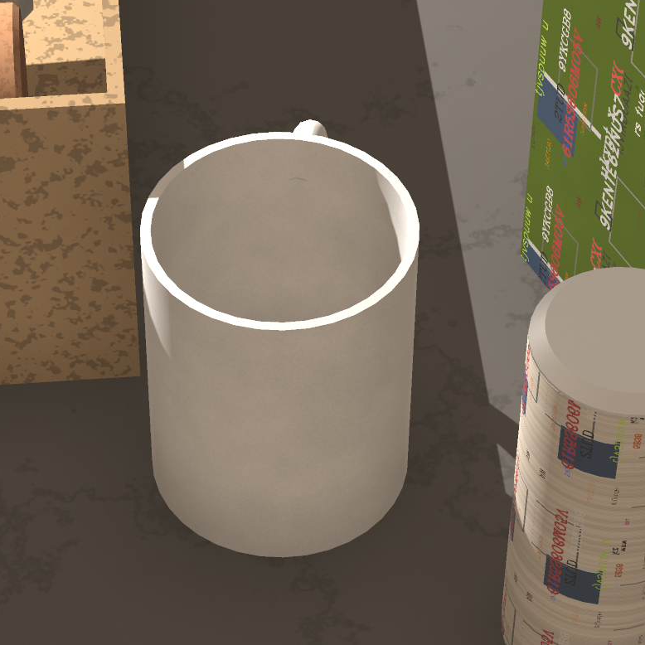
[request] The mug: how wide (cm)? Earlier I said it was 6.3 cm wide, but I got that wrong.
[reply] About 7.9 cm
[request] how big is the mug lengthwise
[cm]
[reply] About 12.9 cm
